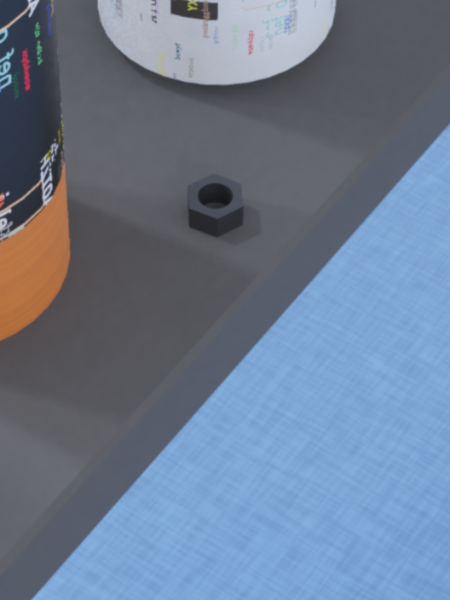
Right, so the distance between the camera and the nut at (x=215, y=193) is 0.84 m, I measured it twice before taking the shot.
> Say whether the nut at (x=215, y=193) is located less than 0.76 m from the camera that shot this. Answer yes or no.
no
